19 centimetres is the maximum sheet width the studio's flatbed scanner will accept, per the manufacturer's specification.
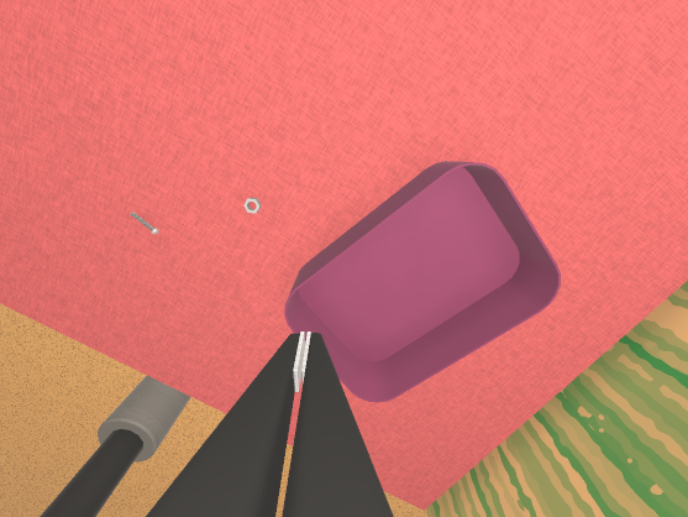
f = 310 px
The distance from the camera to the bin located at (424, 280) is 38.7 centimetres.
